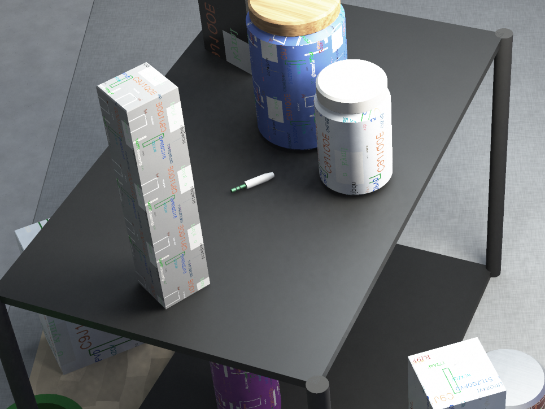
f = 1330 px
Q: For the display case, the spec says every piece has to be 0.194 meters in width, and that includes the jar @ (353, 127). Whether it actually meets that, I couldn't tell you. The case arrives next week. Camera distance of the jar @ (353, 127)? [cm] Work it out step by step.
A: True span ~ 6.2 cm
Edge pixels: (315, 129), (390, 125)
Span in pixels = sqrt((390 - 315)**2 + (129 - 125)**2) = 75 px
Distance = focal length * true span / span in pixels = 1330 * 6.2 / 75 = 109.9 cm
